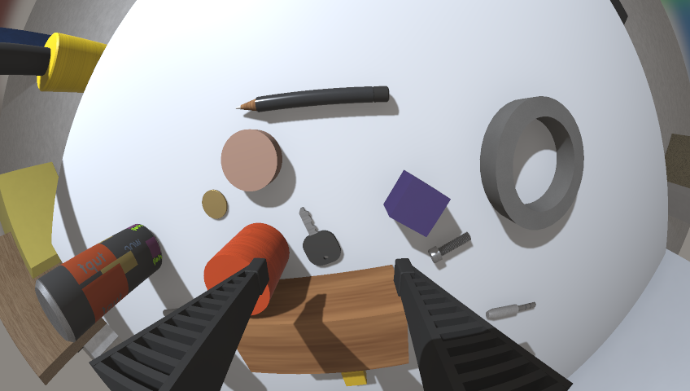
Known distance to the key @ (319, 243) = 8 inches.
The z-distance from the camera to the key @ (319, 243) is 8 inches.
